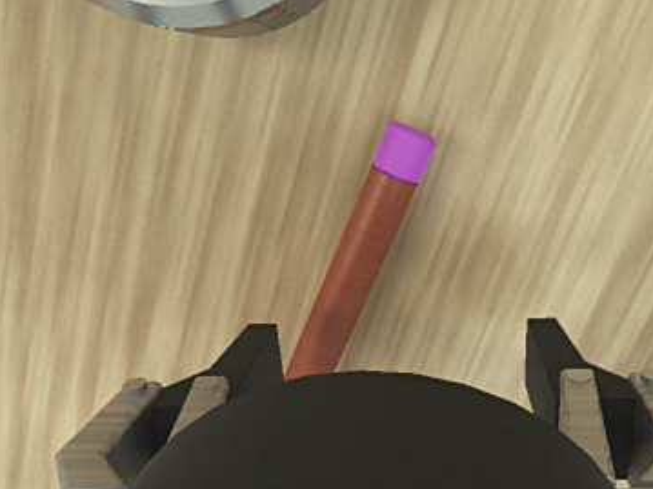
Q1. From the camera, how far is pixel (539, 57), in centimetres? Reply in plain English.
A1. Maybe 14 cm.

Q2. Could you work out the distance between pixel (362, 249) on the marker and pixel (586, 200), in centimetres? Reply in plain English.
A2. About 7 cm, straight-line.

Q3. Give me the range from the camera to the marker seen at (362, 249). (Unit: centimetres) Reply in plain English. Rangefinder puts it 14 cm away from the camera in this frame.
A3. The camera is 14 cm from the marker seen at (362, 249).

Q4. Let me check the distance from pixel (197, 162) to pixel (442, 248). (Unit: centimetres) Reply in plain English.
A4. 7.3 cm

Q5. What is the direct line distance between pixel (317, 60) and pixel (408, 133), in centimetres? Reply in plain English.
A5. I get 3.3 cm.

